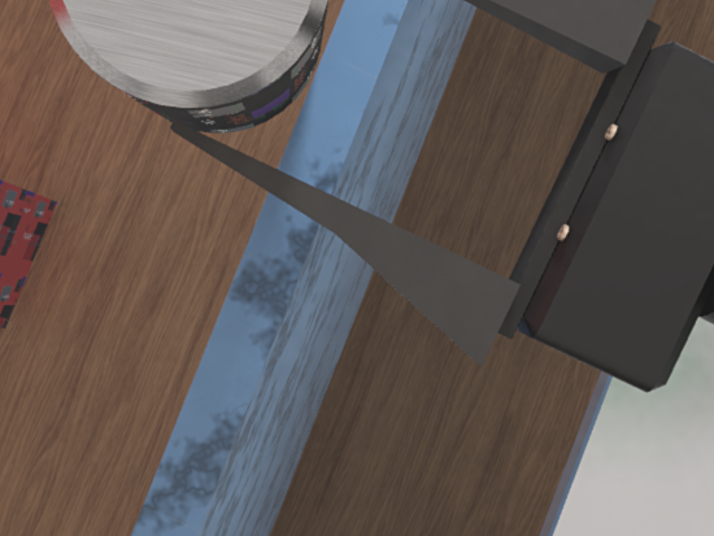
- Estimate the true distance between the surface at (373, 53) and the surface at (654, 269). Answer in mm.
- About 118 millimetres.
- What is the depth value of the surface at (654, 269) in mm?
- About 333 millimetres.
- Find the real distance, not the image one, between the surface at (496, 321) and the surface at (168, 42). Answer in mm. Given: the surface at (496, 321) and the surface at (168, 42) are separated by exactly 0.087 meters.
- 87 millimetres.
